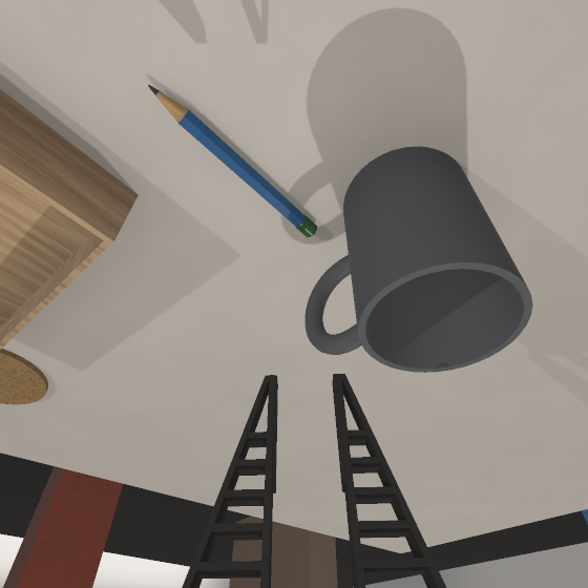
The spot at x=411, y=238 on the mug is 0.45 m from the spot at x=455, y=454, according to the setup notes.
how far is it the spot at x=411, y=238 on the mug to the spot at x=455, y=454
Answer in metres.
0.45 m

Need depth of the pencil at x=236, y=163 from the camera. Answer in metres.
0.235 m

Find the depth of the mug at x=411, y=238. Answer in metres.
0.183 m

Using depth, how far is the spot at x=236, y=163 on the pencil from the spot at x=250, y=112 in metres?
0.028 m

